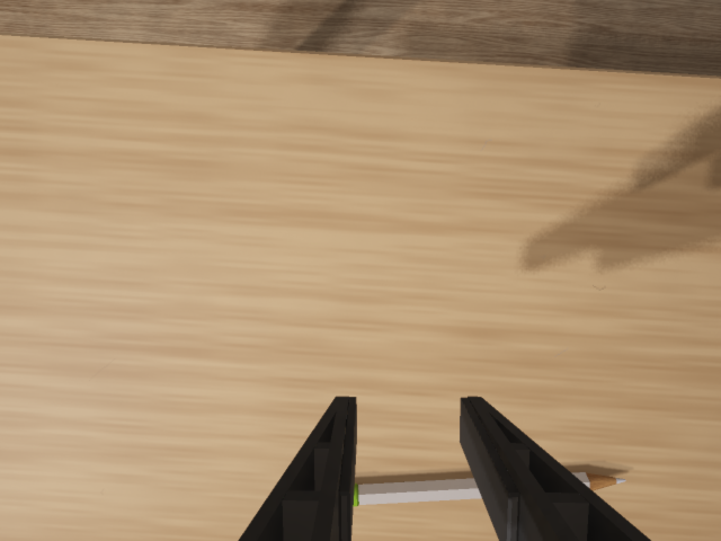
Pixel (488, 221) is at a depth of 0.22 metres.
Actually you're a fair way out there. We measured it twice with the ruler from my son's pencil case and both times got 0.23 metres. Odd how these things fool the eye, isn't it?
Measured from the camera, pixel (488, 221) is 0.23 metres away.
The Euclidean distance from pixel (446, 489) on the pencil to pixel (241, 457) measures 0.11 metres.
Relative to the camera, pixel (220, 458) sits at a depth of 0.241 metres.
